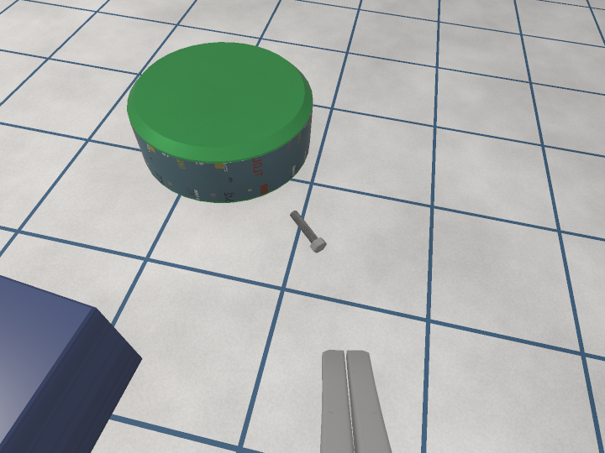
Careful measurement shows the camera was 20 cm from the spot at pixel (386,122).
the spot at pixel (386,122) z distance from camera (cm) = 20
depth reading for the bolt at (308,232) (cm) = 15
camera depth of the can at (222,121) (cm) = 15
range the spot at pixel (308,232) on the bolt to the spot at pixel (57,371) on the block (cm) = 9
